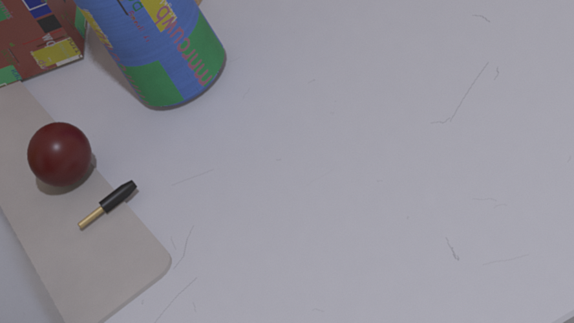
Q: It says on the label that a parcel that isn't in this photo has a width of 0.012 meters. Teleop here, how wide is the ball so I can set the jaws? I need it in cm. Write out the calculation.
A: Depth ≈ 147.5 cm
Endpoints: (27, 154), (91, 154)
Size in pixels = 91 − 27 = 64 px
Focal length ≈ 2420 px
Real size = depth × size in pixels ÷ focal length = 147.5 × 64 ÷ 2420 = 3.9 cm
